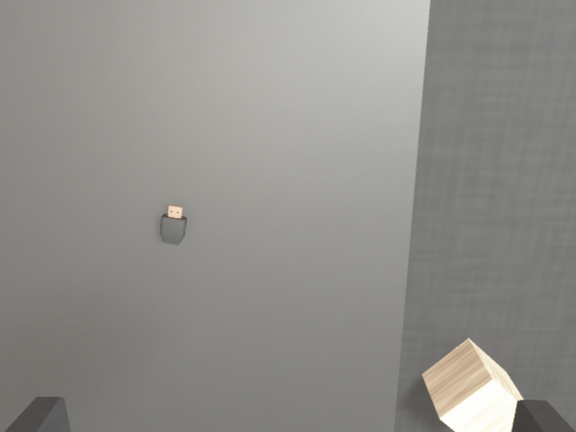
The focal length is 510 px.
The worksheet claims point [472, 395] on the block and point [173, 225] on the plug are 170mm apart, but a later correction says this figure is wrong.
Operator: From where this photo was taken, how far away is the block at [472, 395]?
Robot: 309mm.
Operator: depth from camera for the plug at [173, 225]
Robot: 299mm.
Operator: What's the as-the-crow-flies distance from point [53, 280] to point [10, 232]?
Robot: 39mm.
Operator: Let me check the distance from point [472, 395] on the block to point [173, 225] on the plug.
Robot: 206mm.
